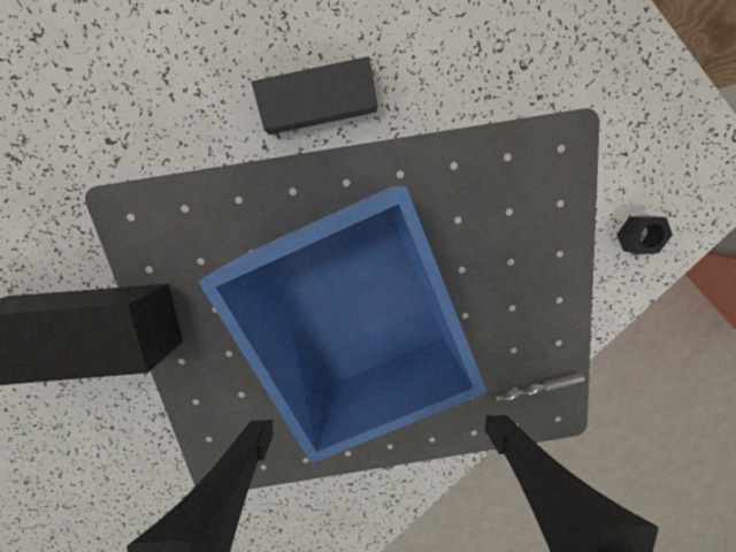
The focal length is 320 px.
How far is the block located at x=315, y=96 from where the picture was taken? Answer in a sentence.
Seen from the camera, the block located at x=315, y=96 lies at a depth of 23 centimetres.
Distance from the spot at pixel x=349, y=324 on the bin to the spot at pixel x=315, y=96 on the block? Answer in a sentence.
The Euclidean distance from the spot at pixel x=315, y=96 on the block to the spot at pixel x=349, y=324 on the bin measures 19 centimetres.
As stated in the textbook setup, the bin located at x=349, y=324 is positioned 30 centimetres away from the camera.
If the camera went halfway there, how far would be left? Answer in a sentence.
That comes to 15 centimetres.
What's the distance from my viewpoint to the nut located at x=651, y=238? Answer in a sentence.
The range from the camera to the nut located at x=651, y=238 is 28.8 centimetres.
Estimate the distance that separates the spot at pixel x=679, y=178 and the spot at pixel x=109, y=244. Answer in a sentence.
In the real scene, the spot at pixel x=679, y=178 and the spot at pixel x=109, y=244 are separated by 50.5 centimetres, point to point.
